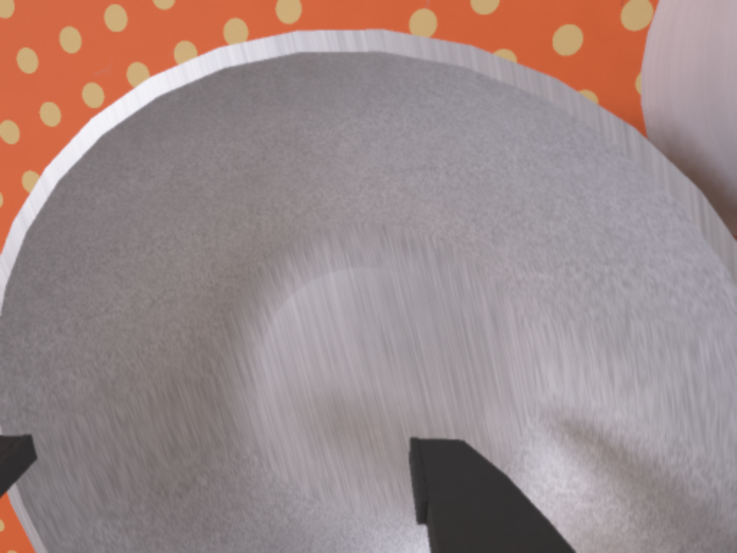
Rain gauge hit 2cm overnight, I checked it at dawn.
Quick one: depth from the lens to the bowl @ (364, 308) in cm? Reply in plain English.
Seen from the camera, the bowl @ (364, 308) lies at a depth of 12.5cm.
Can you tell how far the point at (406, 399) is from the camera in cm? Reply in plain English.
Measured from the camera, the point at (406, 399) is 12.9cm away.
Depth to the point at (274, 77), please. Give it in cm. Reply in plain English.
The depth of the point at (274, 77) is 8.3cm.
